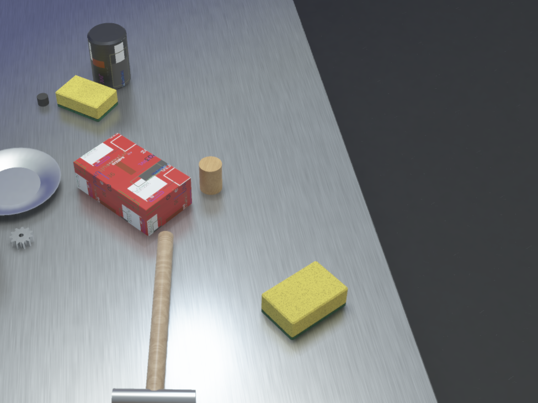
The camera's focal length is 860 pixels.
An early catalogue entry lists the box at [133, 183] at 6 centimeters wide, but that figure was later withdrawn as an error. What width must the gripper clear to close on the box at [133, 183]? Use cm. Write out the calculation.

Depth: about 141.9 cm
Opposite edges: (112, 211), (152, 154)
Apparent span = sqrt((152 - 112)^2 + (211 - 154)^2) = 70 px
Actual span = depth * apparent span / focal length = 141.9 * 70 / 860 = 11.6 cm
